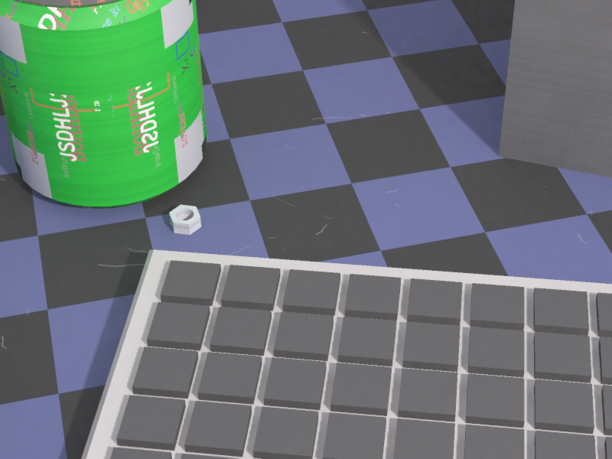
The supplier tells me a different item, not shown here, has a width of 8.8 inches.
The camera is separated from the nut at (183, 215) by 17.6 inches.
